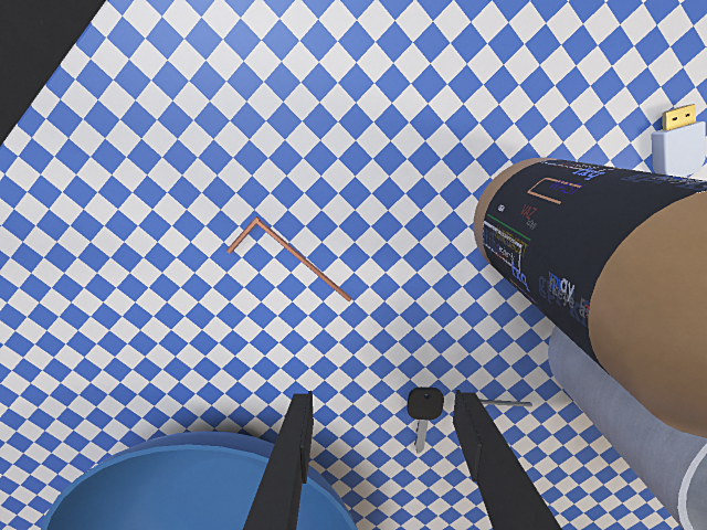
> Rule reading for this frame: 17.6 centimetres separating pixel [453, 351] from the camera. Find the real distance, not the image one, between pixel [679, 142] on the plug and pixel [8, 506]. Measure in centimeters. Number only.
33.2
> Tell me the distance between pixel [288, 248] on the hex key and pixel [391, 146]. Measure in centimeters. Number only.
5.5
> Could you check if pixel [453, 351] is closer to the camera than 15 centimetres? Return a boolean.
false
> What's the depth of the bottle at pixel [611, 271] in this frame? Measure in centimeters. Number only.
7.9
